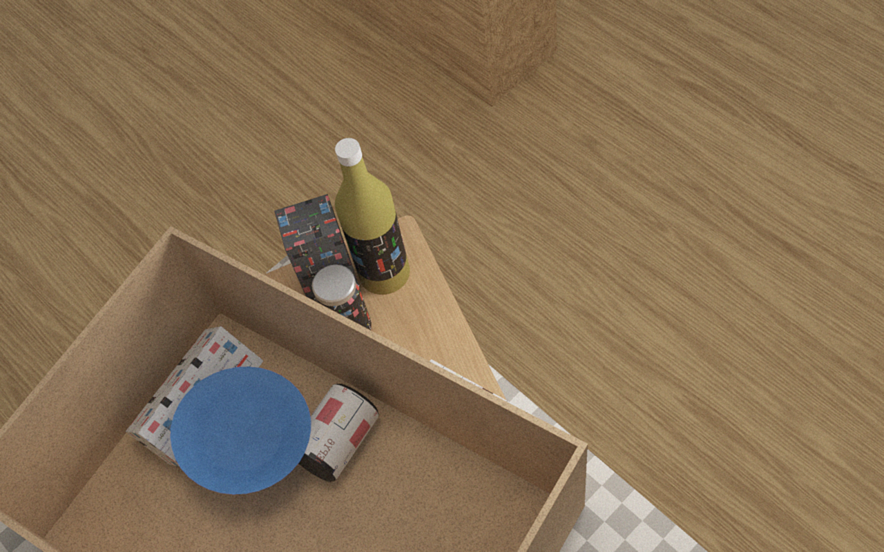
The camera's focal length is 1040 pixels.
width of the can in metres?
approx. 0.07 m
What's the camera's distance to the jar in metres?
approx. 1.37 m
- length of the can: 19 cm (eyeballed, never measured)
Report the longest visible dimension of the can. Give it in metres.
approx. 0.12 m
